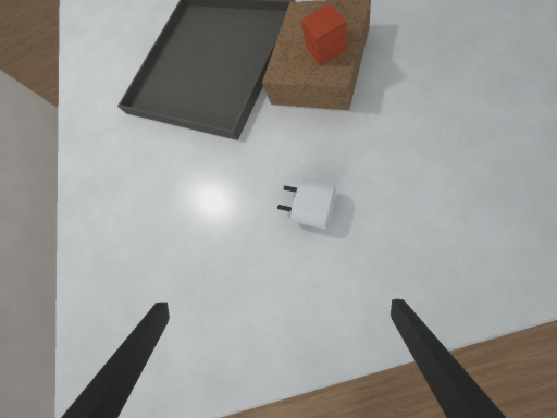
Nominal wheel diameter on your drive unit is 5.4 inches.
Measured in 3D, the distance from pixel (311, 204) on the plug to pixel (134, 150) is 9.1 inches.
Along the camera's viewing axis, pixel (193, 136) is 12.7 inches out.
